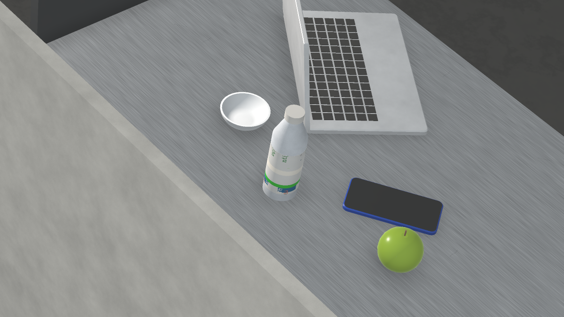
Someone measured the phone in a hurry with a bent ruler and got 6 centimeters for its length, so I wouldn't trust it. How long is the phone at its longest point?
Along its longest axis, the phone measures 15 centimeters.
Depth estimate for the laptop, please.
The depth of the laptop is 258 centimeters.
